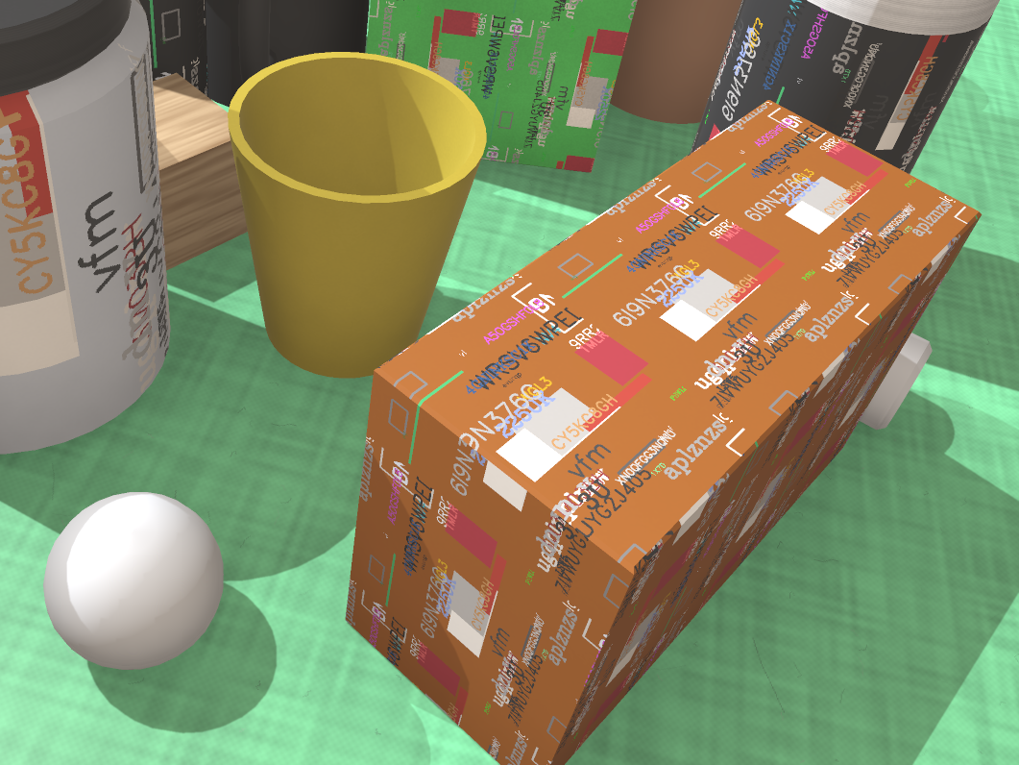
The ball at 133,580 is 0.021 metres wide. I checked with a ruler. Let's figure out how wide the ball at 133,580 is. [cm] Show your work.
Real size ~ 2.1 cm (as stated)
There's nothing to calculate: the width is 2.1 cm.
